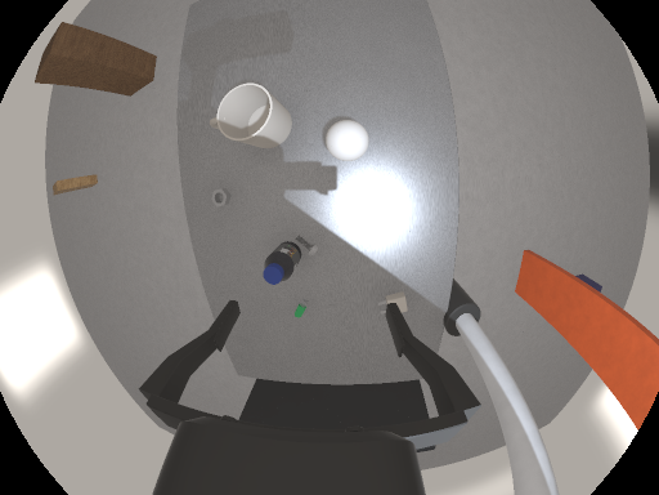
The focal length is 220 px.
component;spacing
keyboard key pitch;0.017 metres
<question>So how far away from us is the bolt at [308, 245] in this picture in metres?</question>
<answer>~0.395 metres.</answer>
